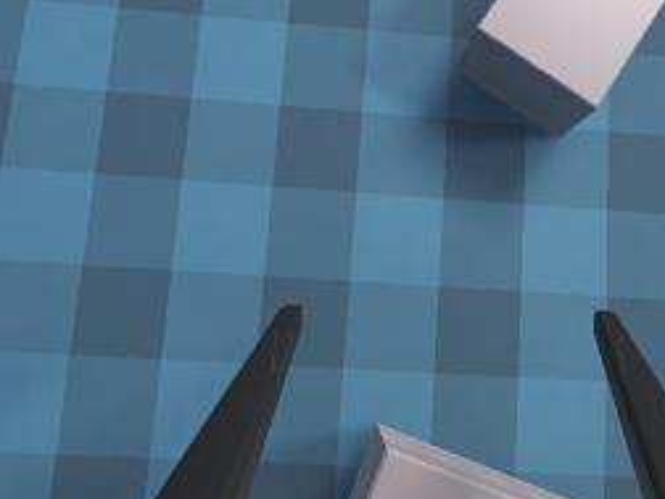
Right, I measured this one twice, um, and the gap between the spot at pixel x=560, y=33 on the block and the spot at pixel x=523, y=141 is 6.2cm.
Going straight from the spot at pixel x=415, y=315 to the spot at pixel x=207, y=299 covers 8.4cm.
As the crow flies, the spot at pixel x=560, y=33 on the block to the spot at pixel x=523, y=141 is 6.2cm.
